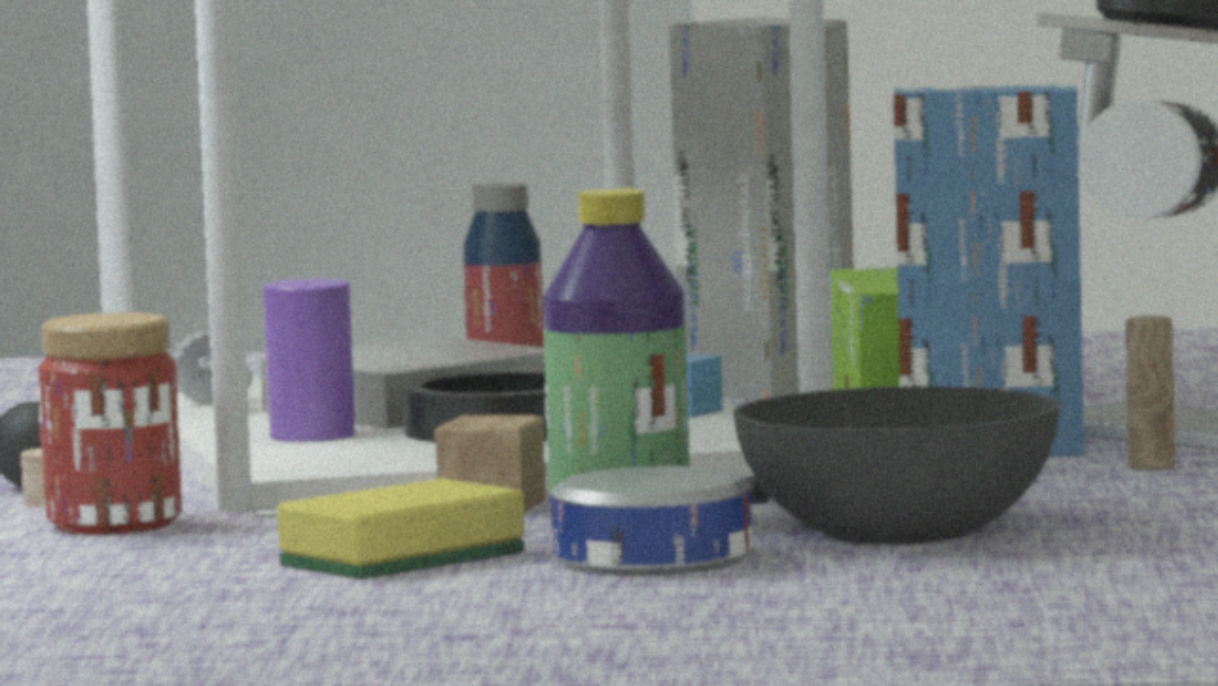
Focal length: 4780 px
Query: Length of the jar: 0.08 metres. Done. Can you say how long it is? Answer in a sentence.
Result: The true length of the jar, not its pixel size, is 0.08 metres.
